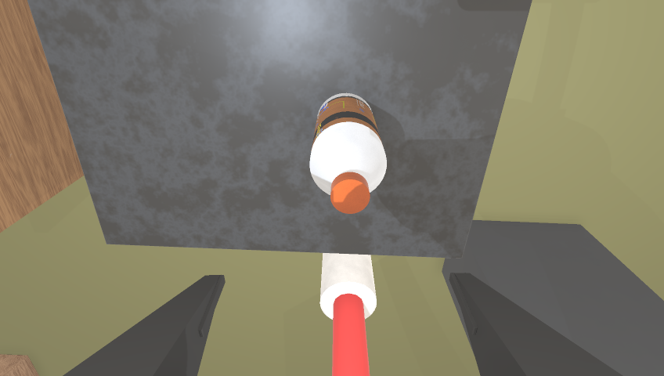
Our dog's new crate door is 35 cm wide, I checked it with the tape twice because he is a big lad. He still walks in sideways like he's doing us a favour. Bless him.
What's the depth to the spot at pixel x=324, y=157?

~29.6 cm.

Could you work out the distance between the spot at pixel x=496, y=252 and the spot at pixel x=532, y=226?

~30.5 cm.

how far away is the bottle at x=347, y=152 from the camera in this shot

~28.7 cm.

